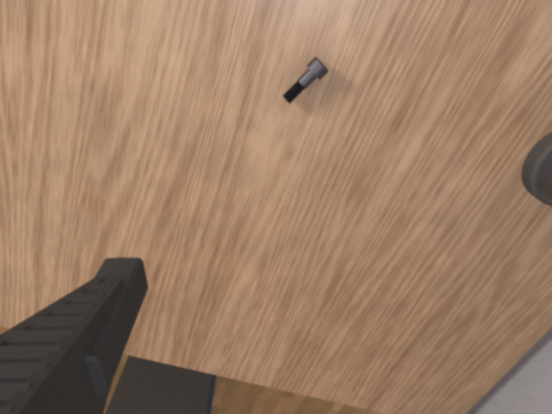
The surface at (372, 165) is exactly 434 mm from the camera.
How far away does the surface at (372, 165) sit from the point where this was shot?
434 mm

